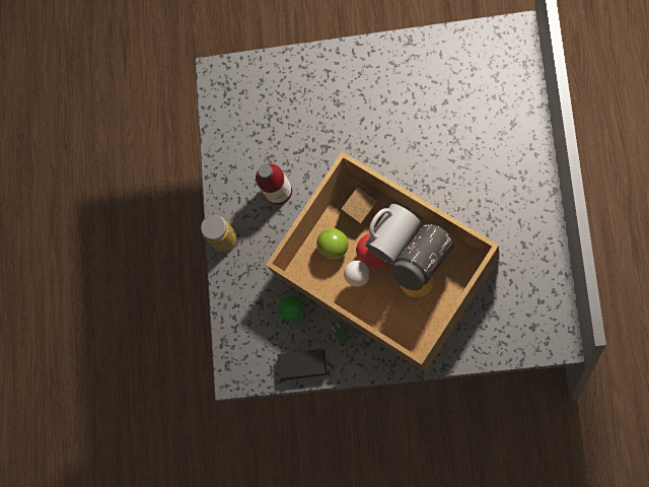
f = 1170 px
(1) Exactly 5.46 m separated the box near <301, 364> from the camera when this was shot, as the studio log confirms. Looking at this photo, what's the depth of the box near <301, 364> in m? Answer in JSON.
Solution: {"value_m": 5.46}
